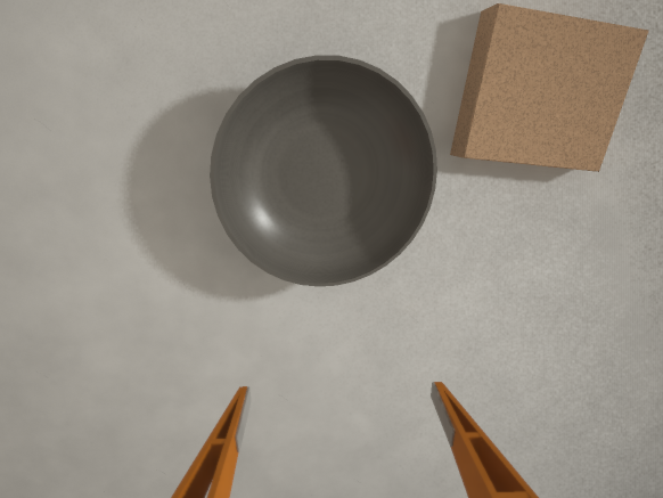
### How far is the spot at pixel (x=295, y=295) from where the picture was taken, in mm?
The spot at pixel (x=295, y=295) has a depth from the camera of 356 millimeters.

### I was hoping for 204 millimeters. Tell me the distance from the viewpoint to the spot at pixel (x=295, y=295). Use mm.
The camera sees the spot at pixel (x=295, y=295) at a depth of 356 millimeters.

